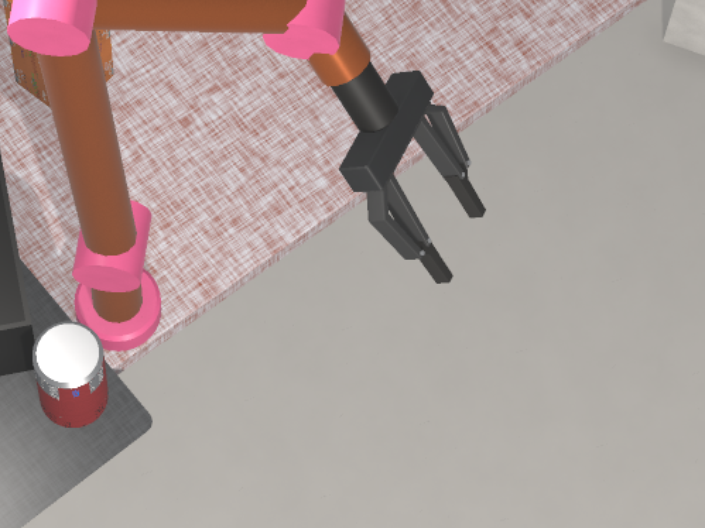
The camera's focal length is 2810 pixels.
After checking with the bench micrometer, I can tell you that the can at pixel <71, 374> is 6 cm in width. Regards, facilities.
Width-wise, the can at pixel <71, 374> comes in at 6 cm.
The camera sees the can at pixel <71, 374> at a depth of 244 cm.
